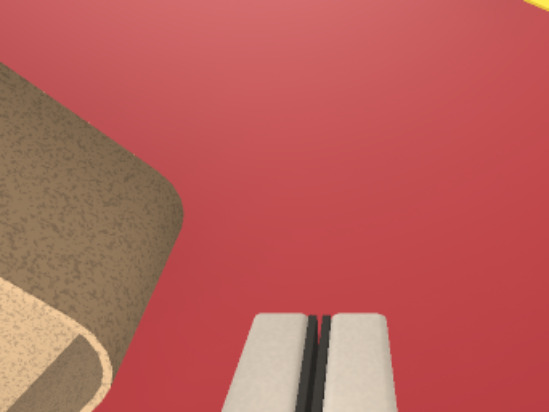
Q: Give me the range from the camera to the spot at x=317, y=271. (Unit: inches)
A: 8.1
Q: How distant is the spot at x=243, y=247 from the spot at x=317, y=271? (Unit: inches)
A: 1
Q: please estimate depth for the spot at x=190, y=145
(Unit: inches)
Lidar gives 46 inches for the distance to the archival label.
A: 7.3
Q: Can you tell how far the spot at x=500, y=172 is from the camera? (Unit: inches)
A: 7
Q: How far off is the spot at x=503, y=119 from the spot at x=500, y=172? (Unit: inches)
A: 0.7
